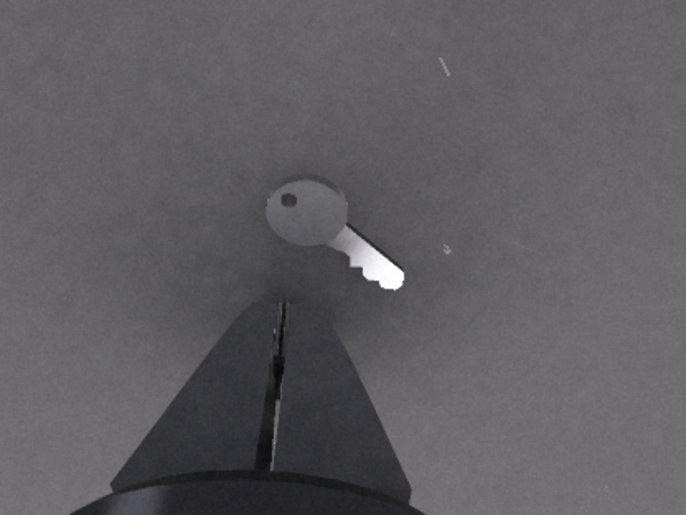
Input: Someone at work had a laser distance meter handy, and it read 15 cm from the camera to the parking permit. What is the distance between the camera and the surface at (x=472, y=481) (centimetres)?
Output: 20.9 cm.
